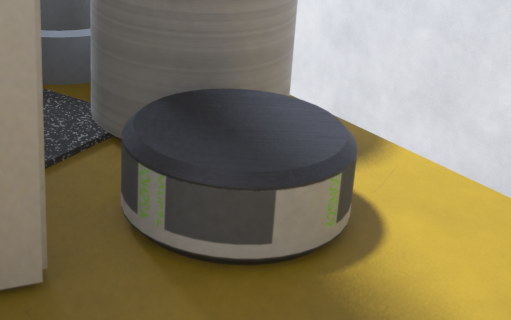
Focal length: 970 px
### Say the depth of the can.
~12.3 in

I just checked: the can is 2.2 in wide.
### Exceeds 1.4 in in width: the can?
yes

